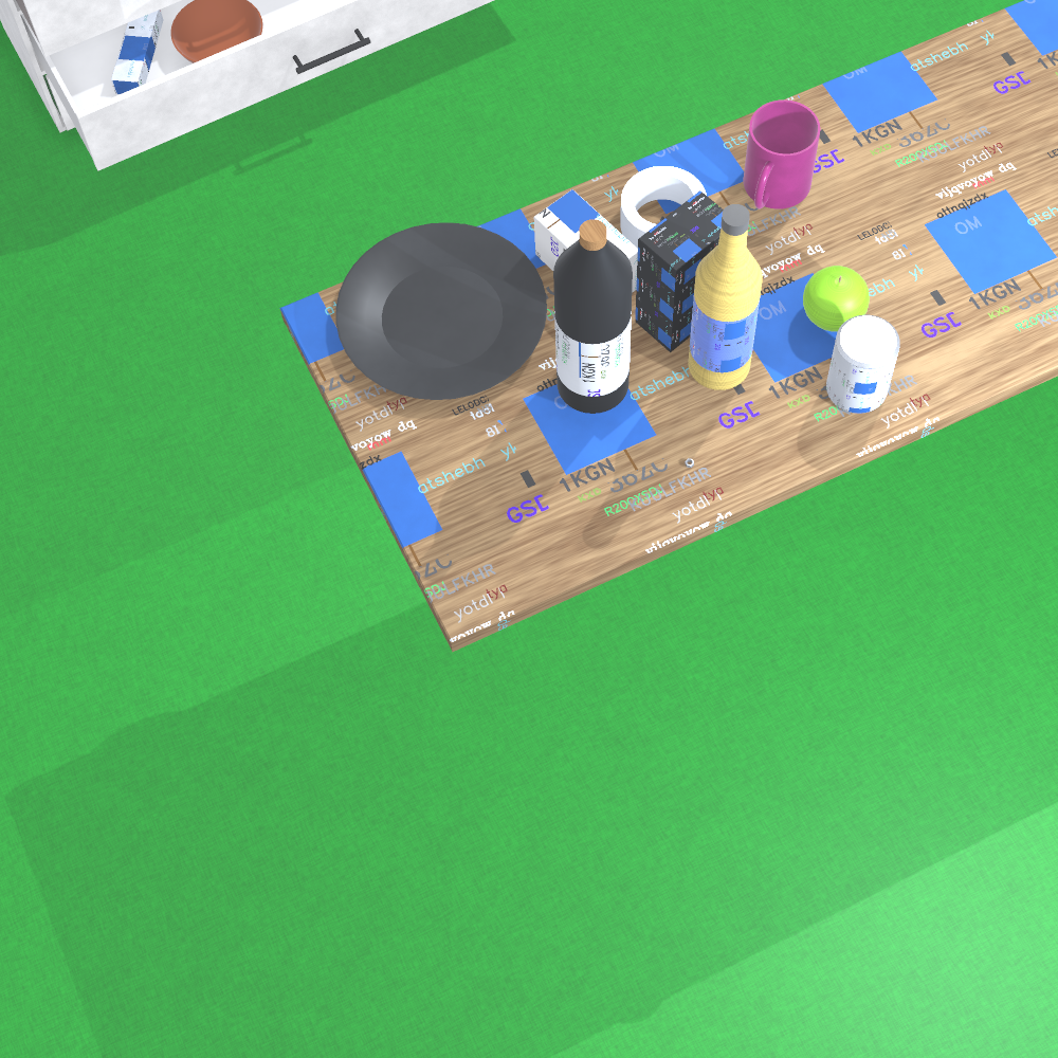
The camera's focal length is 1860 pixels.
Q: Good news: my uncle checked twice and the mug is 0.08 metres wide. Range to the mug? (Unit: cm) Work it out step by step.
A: Actual size: about 8.0 cm (your figure)
Edge pixels: (747, 151), (814, 158)
Size in pixels = sqrt((814 - 747)^2 + (158 - 151)^2) = 67 px
Depth = focal length * actual size / size in pixels = 1860 * 8.0 / 67 = 222.1 cm
